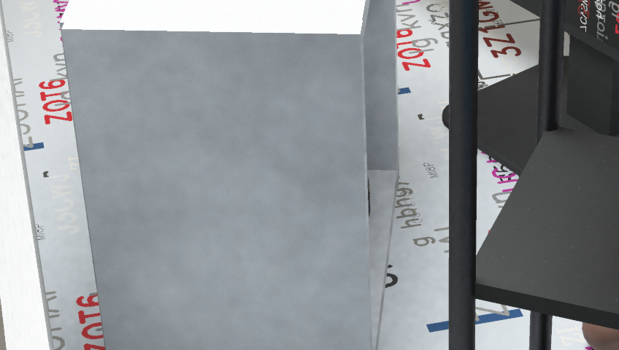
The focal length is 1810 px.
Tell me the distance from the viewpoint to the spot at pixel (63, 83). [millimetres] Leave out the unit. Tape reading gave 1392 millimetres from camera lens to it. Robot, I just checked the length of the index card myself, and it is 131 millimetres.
1392

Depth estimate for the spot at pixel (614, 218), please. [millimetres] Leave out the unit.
903

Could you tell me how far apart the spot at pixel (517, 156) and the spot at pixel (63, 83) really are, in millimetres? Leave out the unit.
362

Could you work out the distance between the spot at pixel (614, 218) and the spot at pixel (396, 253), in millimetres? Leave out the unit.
308

